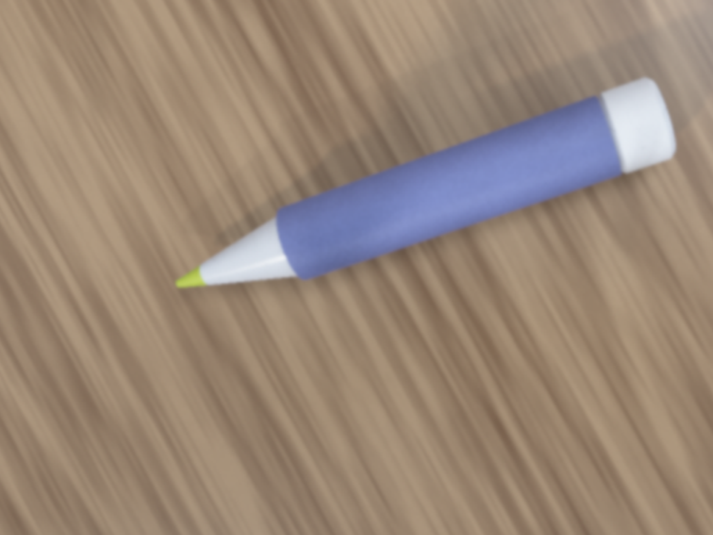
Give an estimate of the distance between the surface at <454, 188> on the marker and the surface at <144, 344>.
3.2 inches
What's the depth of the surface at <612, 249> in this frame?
6 inches
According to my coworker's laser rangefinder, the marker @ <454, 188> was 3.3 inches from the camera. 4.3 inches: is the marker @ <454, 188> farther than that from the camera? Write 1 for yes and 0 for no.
0
